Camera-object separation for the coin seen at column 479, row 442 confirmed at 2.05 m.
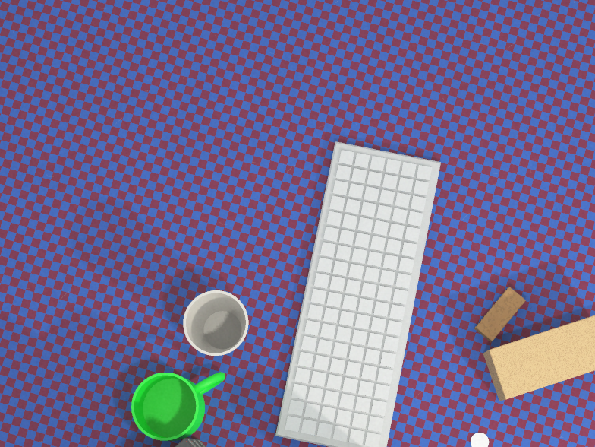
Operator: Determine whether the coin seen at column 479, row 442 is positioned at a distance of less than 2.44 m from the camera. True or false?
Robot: true
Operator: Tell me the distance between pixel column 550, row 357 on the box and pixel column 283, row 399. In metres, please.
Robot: around 0.37 m
